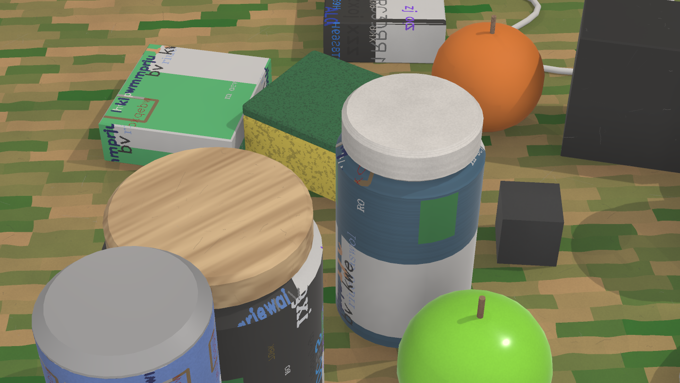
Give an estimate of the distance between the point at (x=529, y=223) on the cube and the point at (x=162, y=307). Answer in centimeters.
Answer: 23.7 centimetres
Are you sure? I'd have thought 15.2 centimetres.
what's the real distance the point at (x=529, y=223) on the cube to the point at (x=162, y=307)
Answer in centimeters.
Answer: 23.7 centimetres
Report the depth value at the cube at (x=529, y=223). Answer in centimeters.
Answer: 51.1 centimetres
